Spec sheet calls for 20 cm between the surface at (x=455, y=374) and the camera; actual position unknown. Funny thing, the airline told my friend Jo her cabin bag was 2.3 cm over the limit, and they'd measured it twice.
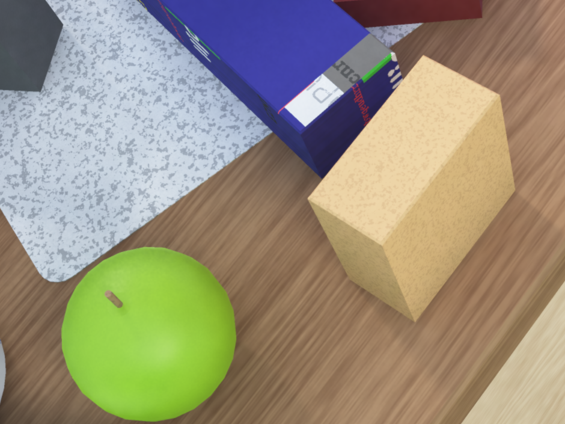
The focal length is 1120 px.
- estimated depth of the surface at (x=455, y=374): 40.3 cm.
